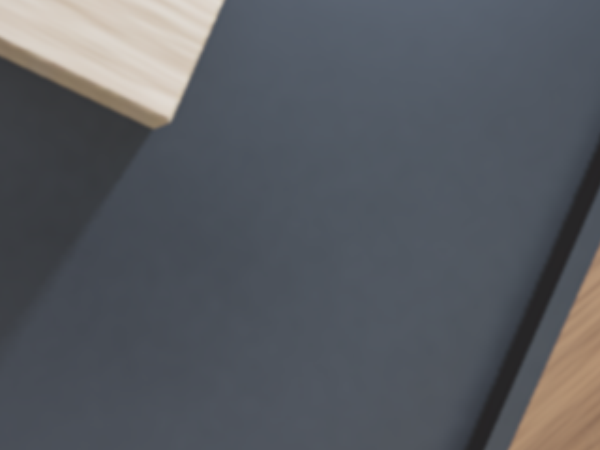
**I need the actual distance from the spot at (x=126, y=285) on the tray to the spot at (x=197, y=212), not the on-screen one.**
Around 25 mm.

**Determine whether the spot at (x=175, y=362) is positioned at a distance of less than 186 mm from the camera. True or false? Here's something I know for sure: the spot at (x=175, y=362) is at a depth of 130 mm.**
true

